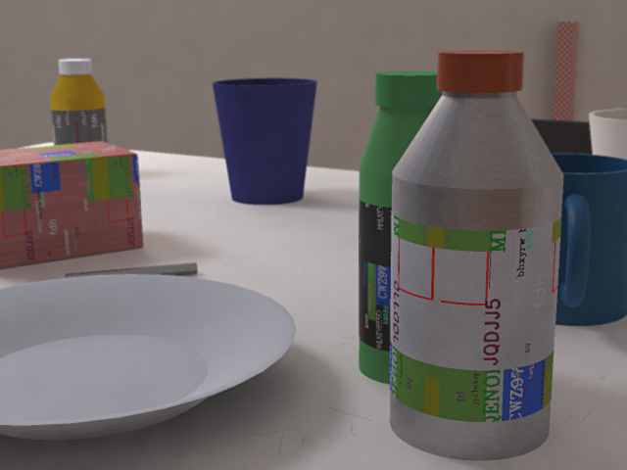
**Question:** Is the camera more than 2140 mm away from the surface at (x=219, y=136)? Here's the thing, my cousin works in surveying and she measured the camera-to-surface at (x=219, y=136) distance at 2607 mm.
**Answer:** Yes

